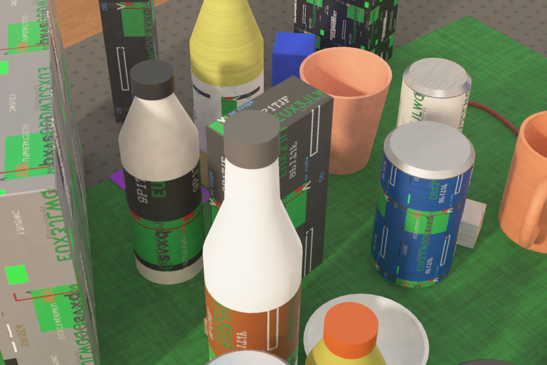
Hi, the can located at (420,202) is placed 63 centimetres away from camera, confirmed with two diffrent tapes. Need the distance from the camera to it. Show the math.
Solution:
Depth ≈ 63.0 cm (your figure)
No estimate is needed, so the answer is 63.0 cm.
